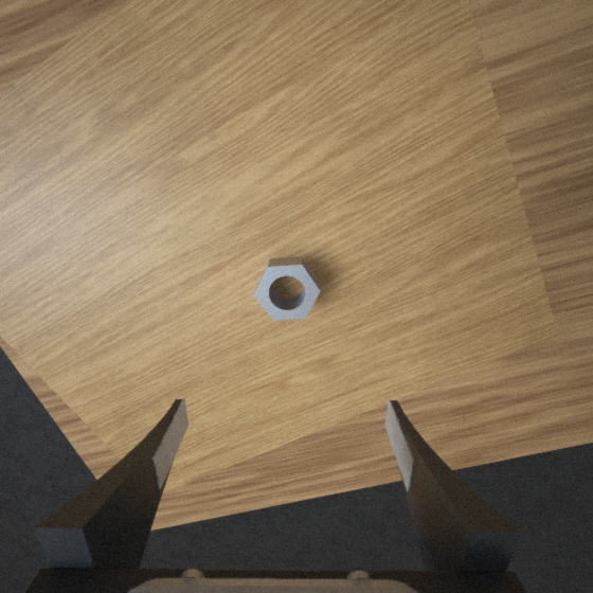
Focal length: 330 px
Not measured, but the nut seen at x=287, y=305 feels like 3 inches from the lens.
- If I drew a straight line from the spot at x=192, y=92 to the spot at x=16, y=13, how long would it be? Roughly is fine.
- approximately 4 inches
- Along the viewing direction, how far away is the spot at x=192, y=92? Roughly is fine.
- approximately 8 inches
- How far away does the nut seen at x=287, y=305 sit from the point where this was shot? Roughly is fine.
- approximately 9 inches
